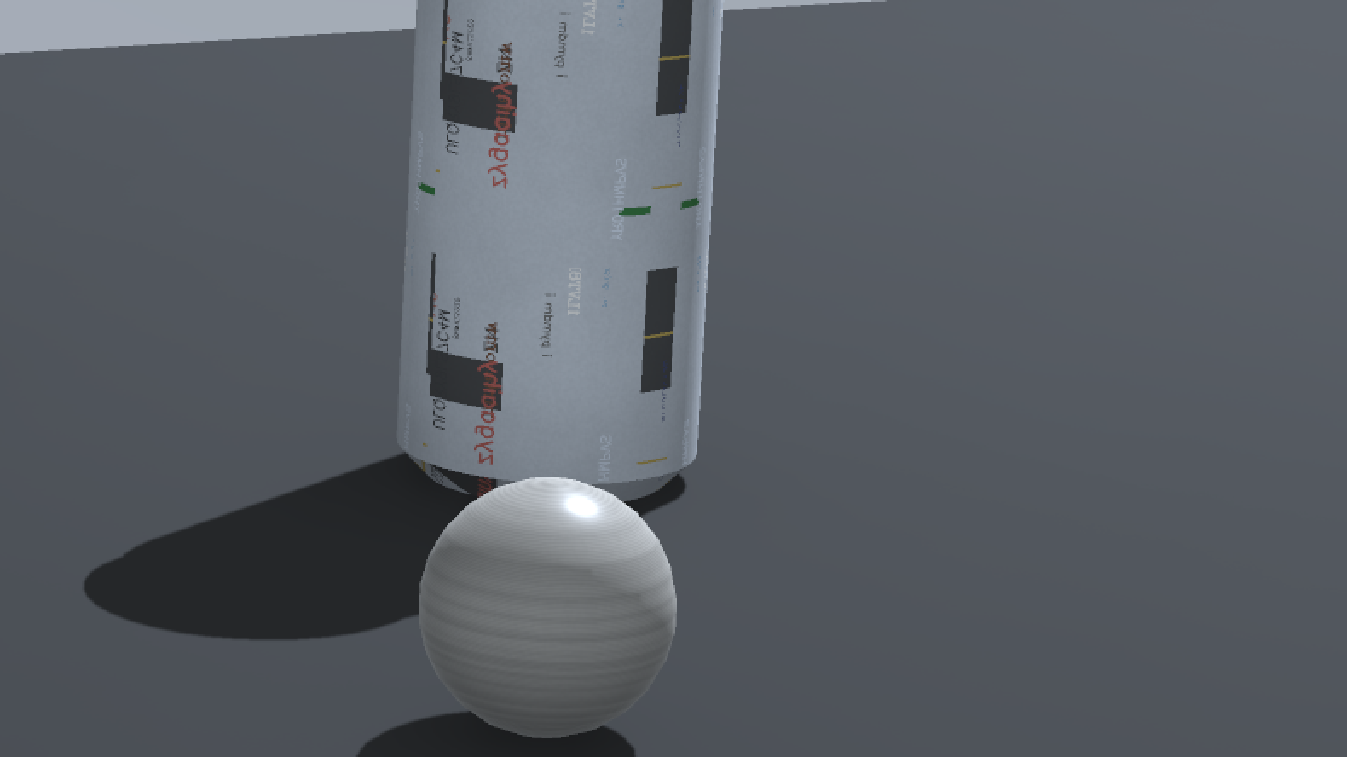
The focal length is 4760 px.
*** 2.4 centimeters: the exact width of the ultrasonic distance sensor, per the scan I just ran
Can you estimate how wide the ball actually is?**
4.2 centimeters

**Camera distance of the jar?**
91.2 centimeters

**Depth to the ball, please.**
76.8 centimeters

